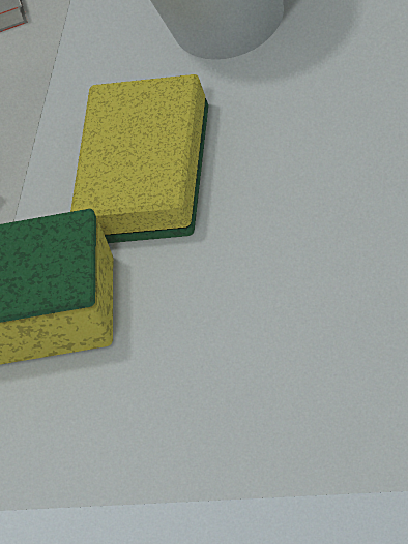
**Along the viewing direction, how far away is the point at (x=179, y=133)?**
1.39 m

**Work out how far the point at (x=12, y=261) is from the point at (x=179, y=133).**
0.11 m

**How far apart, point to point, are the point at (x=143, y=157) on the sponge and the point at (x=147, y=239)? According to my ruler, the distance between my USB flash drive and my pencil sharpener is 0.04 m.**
0.04 m

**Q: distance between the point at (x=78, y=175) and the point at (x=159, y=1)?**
0.1 m

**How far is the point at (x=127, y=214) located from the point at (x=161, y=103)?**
0.07 m

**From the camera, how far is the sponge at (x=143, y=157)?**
1.39 m

